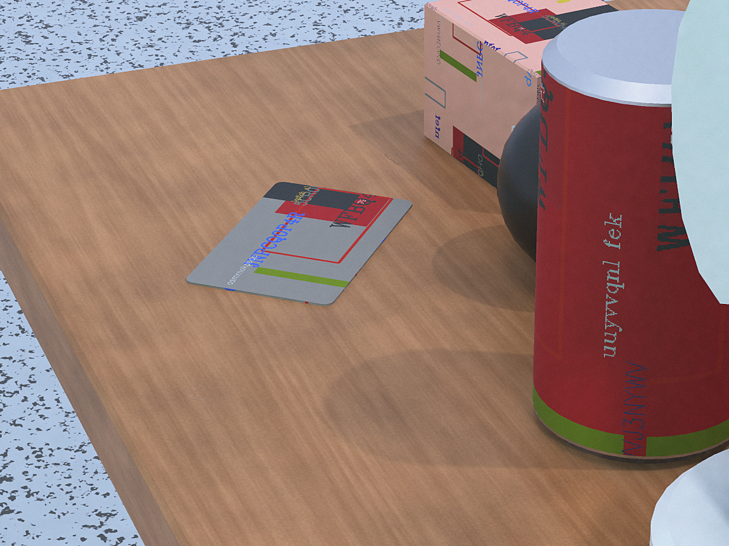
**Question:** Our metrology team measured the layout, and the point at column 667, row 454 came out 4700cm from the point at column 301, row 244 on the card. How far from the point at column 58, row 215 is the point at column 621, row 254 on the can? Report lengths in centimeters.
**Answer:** 26.5cm

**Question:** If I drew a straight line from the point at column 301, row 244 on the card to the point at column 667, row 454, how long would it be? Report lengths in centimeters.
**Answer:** About 18.8cm, going by the photo. Is 4700cm a typo?

